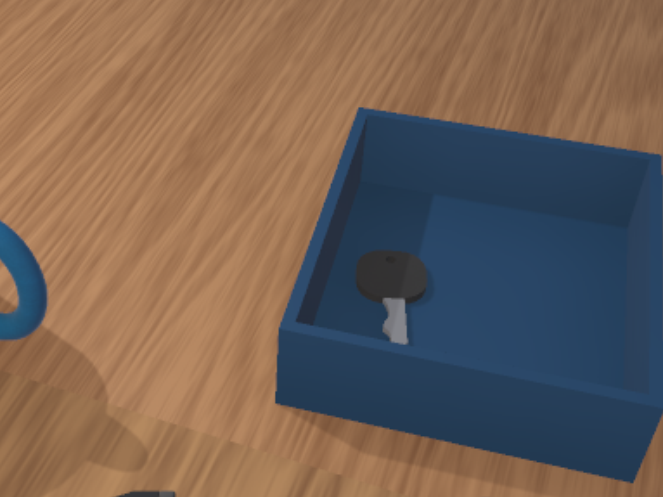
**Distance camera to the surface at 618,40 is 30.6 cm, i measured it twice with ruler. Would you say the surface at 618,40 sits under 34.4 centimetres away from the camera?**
Yep

